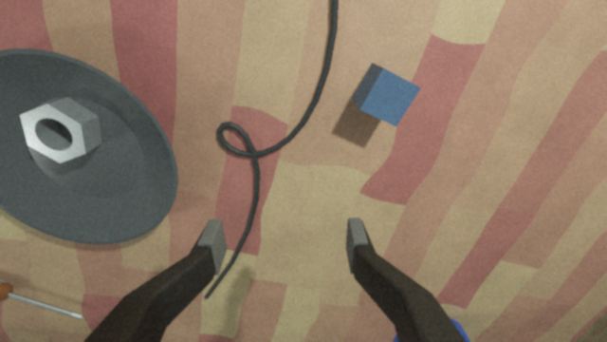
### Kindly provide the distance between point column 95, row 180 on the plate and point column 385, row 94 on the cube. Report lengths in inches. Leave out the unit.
9.6

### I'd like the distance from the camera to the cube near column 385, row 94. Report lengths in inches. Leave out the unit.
7.5

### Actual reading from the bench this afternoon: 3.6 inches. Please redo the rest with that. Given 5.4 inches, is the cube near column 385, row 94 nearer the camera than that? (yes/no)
Yes.

